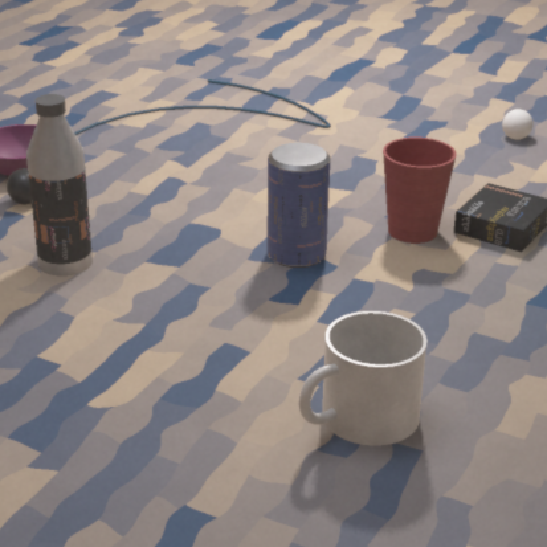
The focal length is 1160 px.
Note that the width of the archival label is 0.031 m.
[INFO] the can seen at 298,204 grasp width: 0.06 m.
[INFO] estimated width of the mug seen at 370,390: 0.1 m.
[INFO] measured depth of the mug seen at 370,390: 0.98 m.
